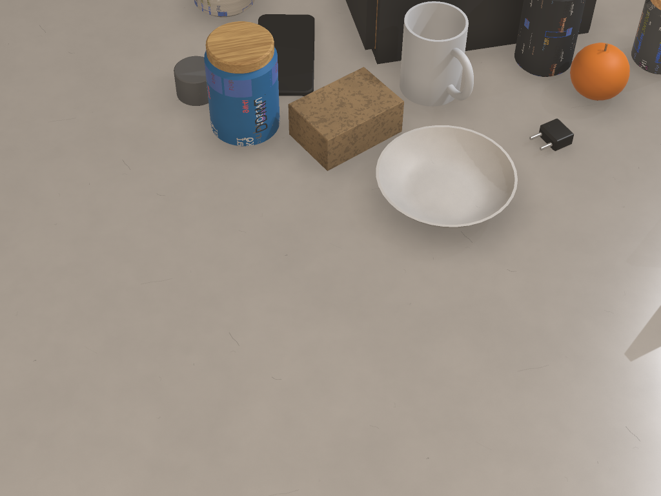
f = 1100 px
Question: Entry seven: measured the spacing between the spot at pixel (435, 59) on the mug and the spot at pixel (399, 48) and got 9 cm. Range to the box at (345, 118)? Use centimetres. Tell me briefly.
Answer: Depth: 107 cm.

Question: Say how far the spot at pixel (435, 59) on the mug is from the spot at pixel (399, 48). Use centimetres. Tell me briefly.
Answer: 9 cm, going by the figure you gave.

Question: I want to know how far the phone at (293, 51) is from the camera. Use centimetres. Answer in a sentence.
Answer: That's 119 cm.

